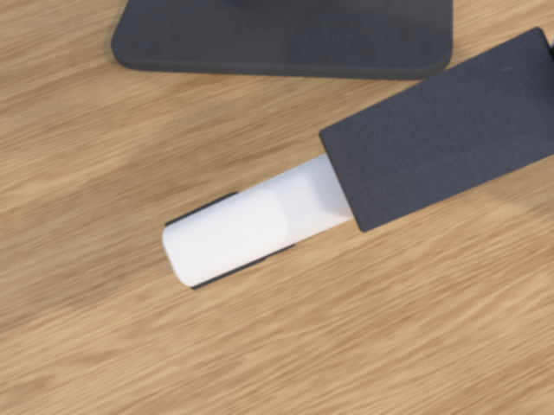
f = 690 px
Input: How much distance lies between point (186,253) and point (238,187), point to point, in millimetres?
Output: 171 millimetres.
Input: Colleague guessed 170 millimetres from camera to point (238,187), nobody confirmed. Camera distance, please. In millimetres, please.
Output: 376 millimetres.
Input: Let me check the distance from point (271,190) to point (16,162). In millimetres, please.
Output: 255 millimetres.
